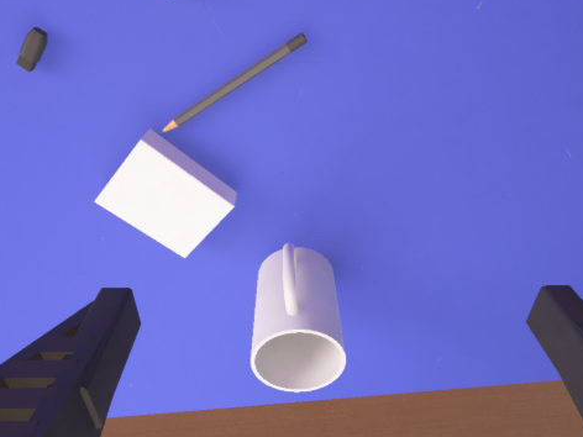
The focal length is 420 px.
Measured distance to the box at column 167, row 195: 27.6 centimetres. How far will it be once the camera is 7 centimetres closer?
20.6 centimetres.

